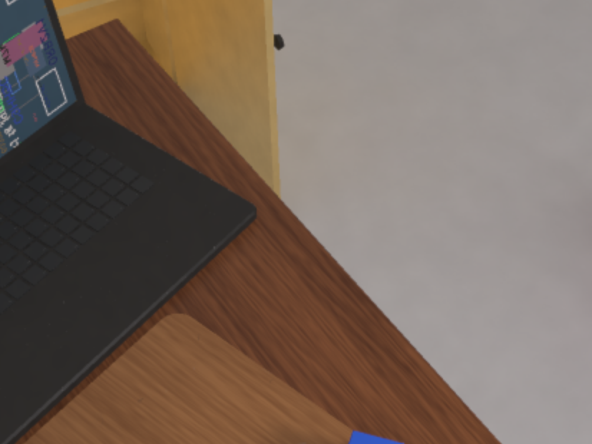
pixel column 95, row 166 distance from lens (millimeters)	1024
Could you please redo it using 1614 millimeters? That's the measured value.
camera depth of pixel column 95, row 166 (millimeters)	1614
